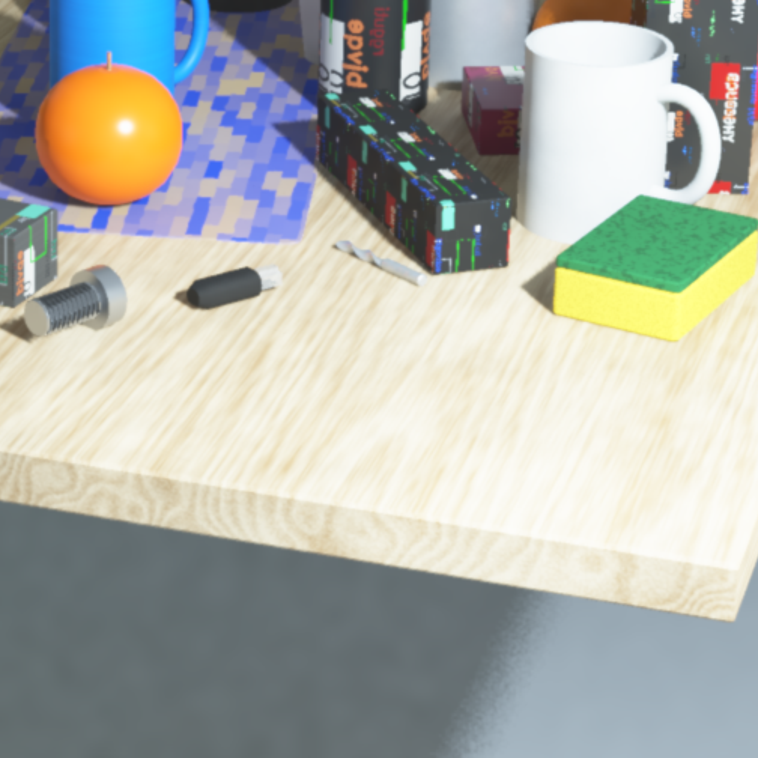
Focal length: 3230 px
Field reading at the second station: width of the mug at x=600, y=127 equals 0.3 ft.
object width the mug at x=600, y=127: 0.3 ft
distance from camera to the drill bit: 4.9 ft
